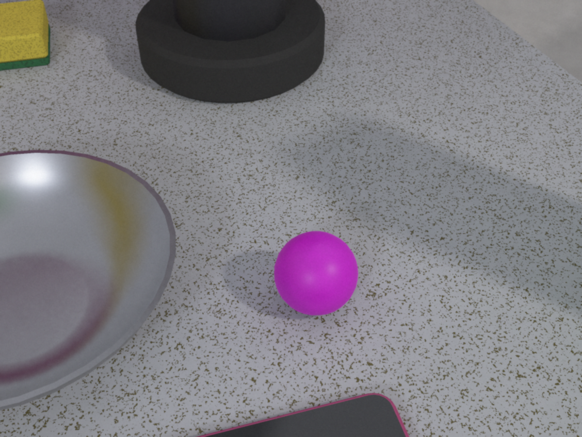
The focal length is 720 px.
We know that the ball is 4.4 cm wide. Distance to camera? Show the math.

Physical size = 4.4 cm (your figure)
Opposite edges: (274, 273), (358, 273)
Size in pixels = 358 - 274 = 84 px
Distance = focal length * physical size / size in pixels = 720 * 4.4 / 84 = 37.7 cm
